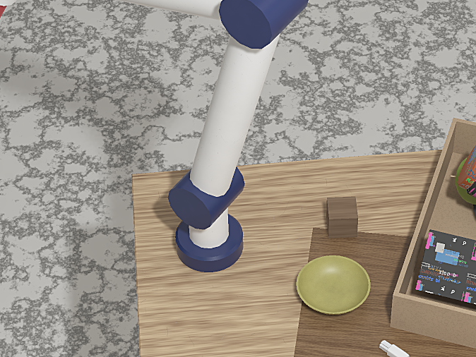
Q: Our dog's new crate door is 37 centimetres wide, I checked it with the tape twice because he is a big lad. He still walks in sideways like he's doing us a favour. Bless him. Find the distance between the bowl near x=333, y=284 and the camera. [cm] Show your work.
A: True span: about 10.9 cm
Endpoints: (296, 285), (370, 285)
Span in the image = 370 - 296 = 74 px
Focal length: about 1420 px
Distance from the camera = focal length * true span / span in the image = 1420 * 10.9 / 74 = 209.2 cm
